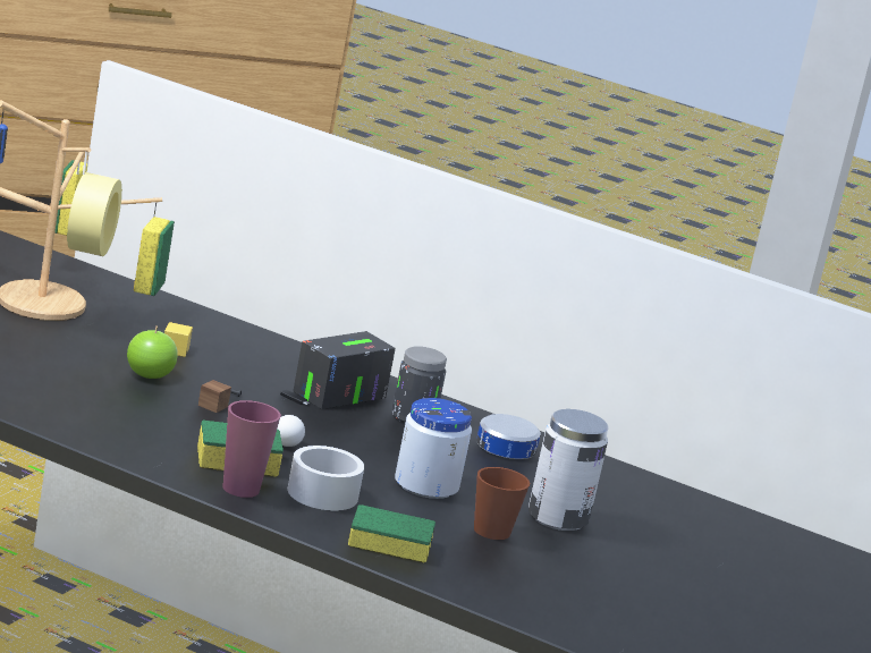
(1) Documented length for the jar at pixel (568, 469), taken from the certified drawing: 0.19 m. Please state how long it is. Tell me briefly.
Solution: According to the information above, 0.19 m.
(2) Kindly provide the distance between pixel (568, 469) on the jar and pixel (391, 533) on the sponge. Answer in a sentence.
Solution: It comes to 0.33 m.
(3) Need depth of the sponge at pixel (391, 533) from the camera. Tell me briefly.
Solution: 3.94 m.
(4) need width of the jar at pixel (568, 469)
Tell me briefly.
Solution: 0.1 m
